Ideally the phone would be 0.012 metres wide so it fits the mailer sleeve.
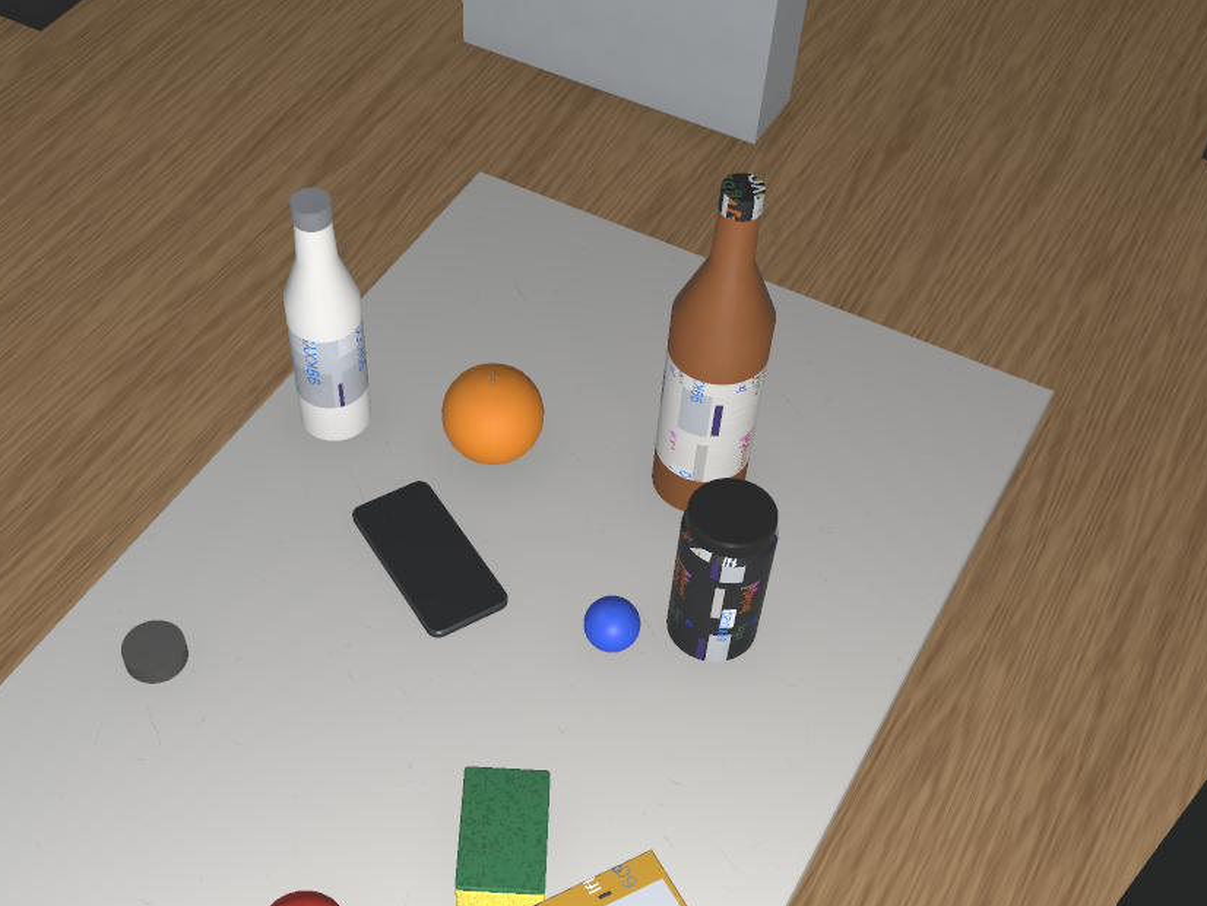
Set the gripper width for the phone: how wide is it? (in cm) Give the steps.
Distance from the camera ≈ 122.9 cm
Endpoints: (393, 582), (464, 535)
Span in pixels = √((464 − 393)² + (582 − 535)²) = 85 px
Focal length ≈ 1560 px
Actual span = distance from the camera × span in pixels ÷ focal length = 122.9 × 85 ÷ 1560 = 6.7 cm
